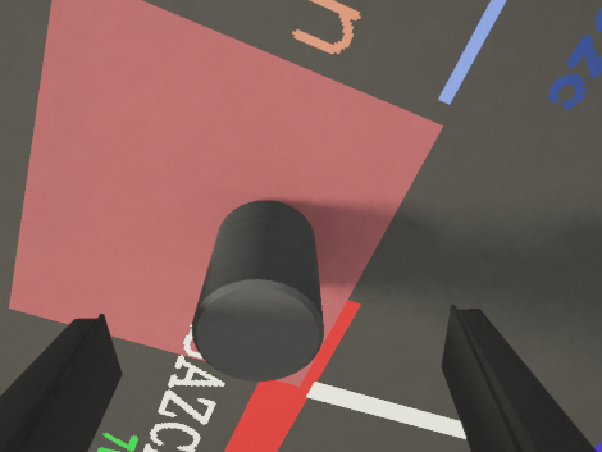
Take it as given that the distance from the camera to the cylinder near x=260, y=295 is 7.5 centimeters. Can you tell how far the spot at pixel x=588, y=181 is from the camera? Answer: 10.2 centimeters
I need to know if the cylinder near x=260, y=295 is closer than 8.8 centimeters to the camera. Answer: yes
